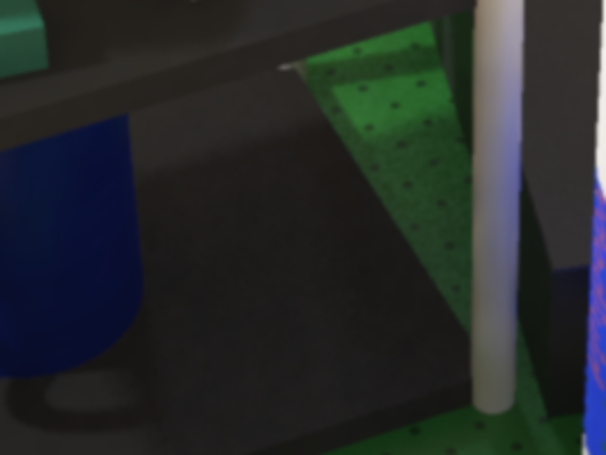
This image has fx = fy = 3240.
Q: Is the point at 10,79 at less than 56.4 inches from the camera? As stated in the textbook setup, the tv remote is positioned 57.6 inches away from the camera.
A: Yes.
